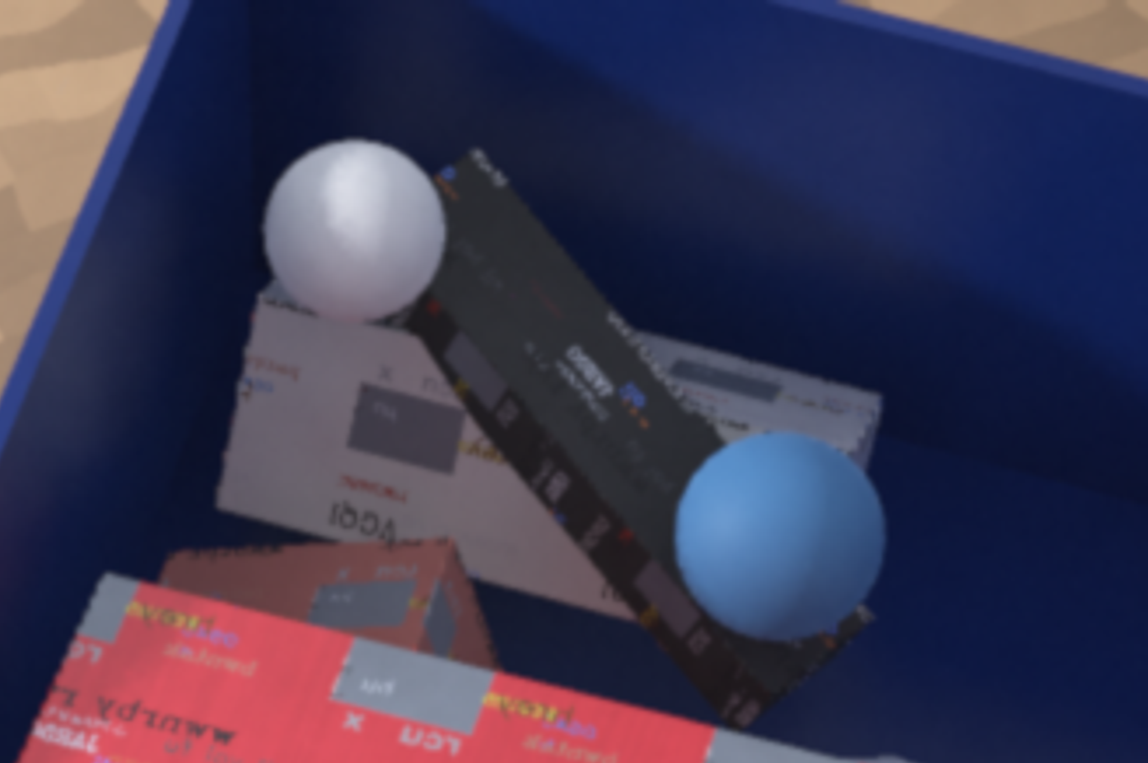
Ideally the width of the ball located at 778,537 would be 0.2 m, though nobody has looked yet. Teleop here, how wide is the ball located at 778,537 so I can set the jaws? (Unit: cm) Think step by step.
Distance from the camera ≈ 162.6 cm
Edges: (677, 535), (883, 535)
Apparent size = 883 − 677 = 206 px
Focal length ≈ 5230 px
Actual size = distance from the camera × apparent size ÷ focal length = 162.6 × 206 ÷ 5230 = 6.4 cm
